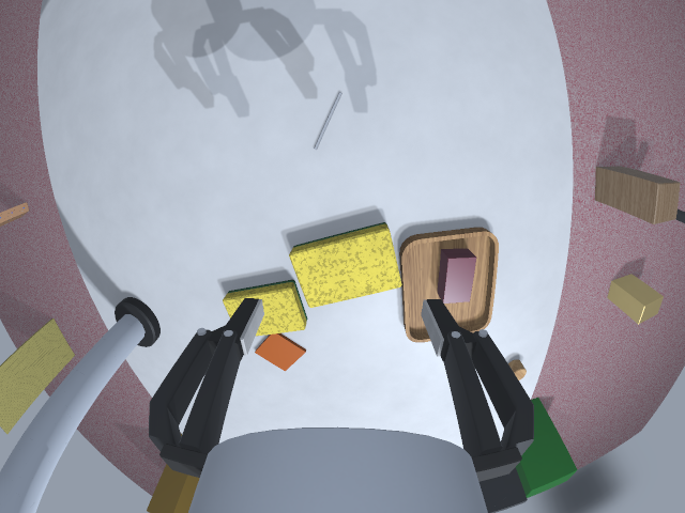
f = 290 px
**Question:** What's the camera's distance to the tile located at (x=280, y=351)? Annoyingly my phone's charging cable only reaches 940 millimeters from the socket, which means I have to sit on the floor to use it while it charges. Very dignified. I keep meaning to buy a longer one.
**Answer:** 391 millimeters

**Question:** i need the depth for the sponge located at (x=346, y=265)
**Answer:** 314 millimeters

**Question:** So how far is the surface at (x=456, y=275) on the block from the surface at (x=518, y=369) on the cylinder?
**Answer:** 236 millimeters

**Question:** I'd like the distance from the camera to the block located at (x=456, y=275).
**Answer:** 309 millimeters

